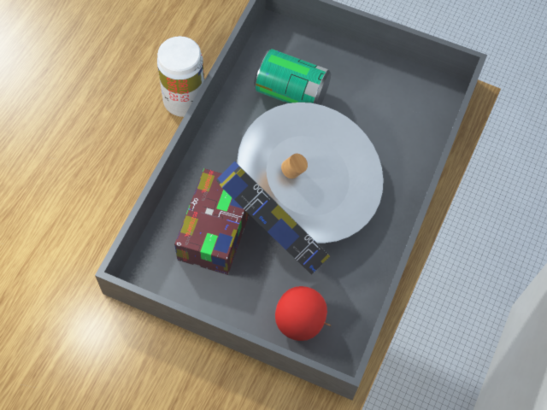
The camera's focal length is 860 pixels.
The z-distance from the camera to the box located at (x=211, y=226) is 127 cm.
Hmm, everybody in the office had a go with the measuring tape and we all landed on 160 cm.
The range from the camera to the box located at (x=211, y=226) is 160 cm.
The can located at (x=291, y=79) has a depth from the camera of 174 cm.
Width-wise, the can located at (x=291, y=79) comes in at 9 cm.
